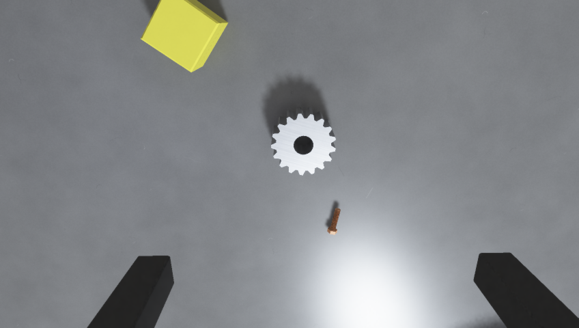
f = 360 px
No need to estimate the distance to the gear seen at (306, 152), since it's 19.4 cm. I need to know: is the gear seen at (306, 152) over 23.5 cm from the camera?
No

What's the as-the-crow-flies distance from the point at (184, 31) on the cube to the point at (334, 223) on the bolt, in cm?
13.5

